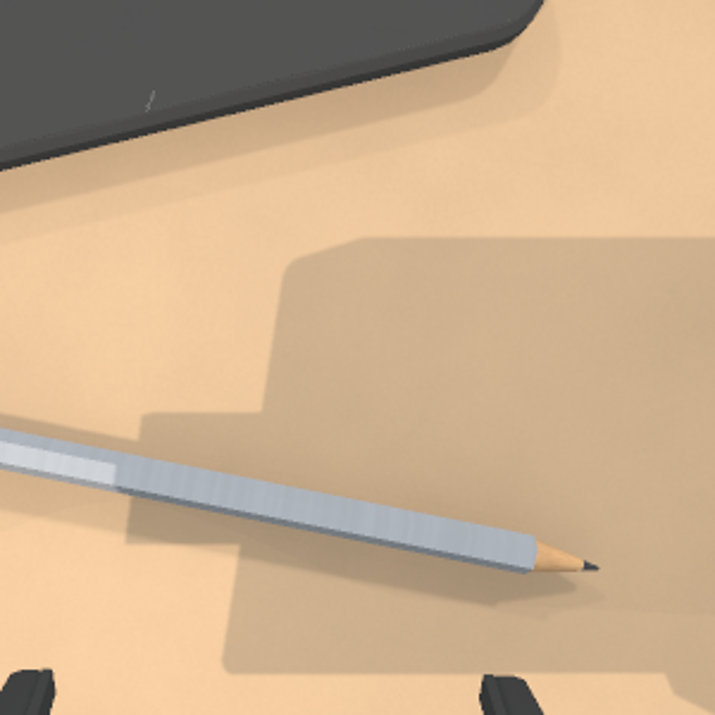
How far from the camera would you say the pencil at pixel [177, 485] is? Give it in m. ~0.14 m
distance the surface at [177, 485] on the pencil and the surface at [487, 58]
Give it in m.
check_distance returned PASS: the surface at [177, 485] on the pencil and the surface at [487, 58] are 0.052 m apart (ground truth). 0.052 m
